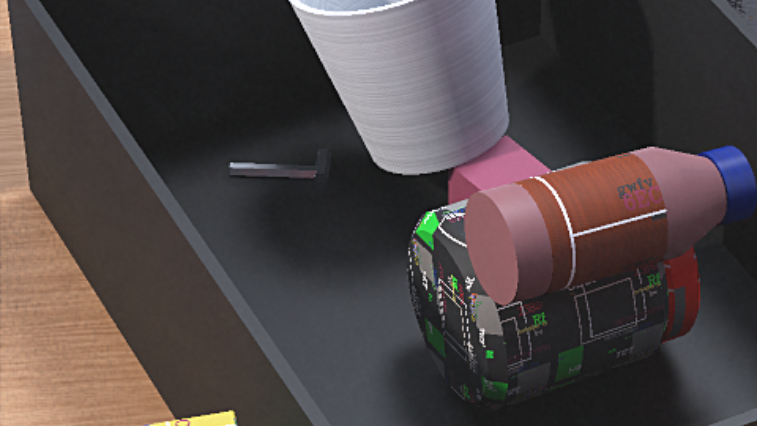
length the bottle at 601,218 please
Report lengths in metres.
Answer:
about 0.12 m
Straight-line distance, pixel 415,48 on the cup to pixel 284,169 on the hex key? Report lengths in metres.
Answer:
about 0.11 m
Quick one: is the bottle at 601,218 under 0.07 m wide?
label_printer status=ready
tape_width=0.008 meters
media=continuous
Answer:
yes
